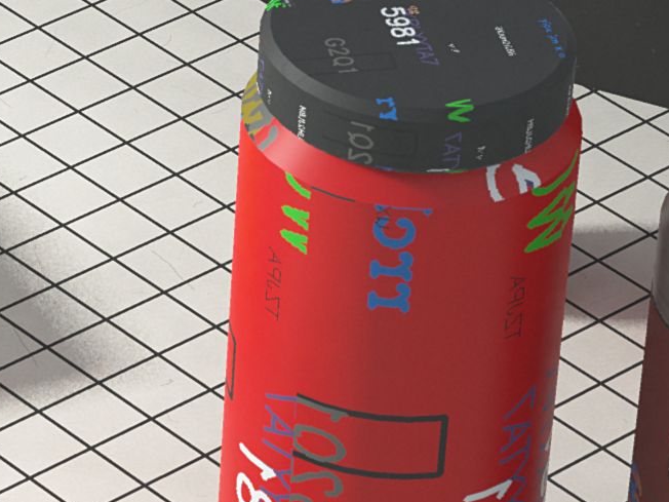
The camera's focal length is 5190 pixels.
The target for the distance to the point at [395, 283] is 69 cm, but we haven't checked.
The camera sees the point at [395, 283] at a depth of 101 cm.
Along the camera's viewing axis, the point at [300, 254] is 102 cm out.
